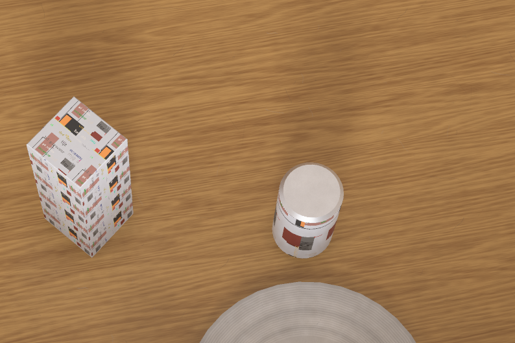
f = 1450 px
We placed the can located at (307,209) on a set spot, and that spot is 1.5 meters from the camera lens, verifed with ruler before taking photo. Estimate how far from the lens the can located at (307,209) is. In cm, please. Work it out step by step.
Depth ≈ 150.0 cm (from the question)
Answer: 150.0 cm
